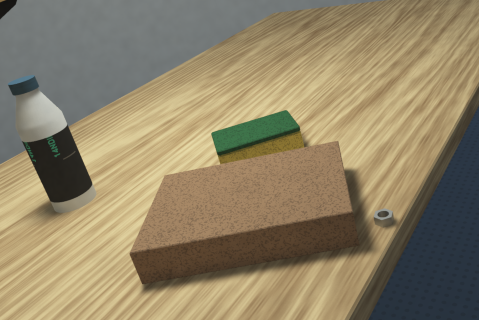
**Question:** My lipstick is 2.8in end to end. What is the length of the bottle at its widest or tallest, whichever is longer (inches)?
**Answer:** 7in.

